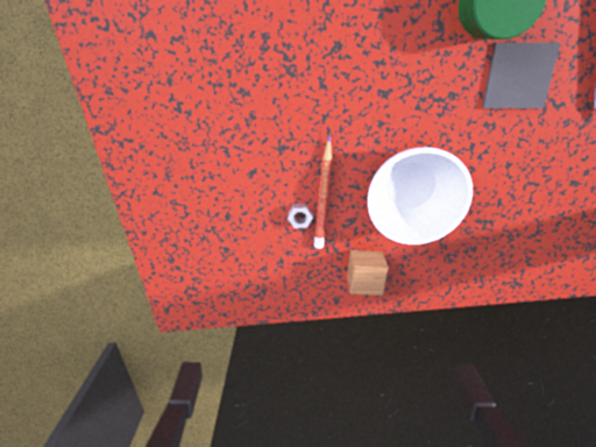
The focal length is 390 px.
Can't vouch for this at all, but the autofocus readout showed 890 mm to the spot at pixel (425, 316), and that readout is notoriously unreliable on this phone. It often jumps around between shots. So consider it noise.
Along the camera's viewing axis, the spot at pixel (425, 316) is 776 mm out.
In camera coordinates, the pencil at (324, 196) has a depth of 343 mm.
